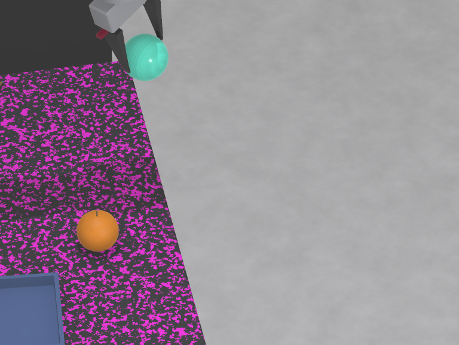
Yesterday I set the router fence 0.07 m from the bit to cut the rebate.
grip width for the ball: 0.06 m
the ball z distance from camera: 3.96 m
